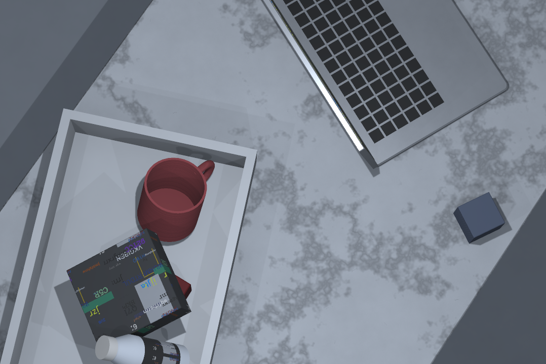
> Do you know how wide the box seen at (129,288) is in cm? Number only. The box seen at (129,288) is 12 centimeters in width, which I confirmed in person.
12
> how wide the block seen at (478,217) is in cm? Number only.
5
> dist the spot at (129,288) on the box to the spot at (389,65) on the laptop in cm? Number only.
46
